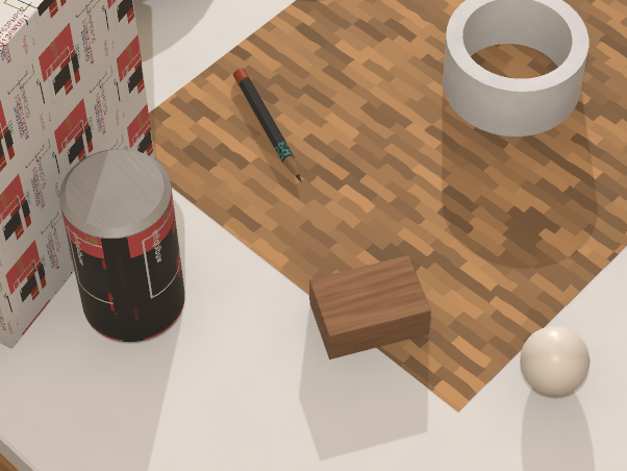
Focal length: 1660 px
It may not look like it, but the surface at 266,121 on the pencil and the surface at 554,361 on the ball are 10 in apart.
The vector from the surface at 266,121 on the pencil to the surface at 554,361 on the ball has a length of 10 in.
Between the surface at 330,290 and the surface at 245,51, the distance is 8.4 in.
